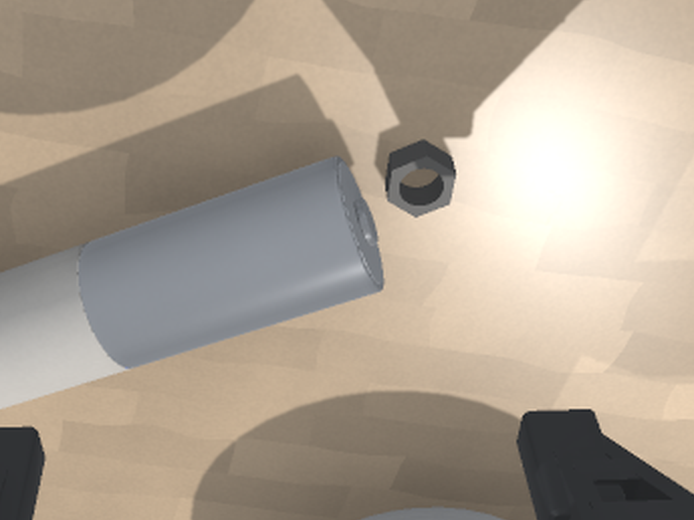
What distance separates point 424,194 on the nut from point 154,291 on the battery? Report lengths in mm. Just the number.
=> 44
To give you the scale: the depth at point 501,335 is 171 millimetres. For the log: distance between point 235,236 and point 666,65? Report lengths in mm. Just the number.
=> 66
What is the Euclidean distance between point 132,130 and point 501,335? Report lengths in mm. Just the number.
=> 74
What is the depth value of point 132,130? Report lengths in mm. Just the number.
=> 141
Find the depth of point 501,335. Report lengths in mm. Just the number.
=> 171
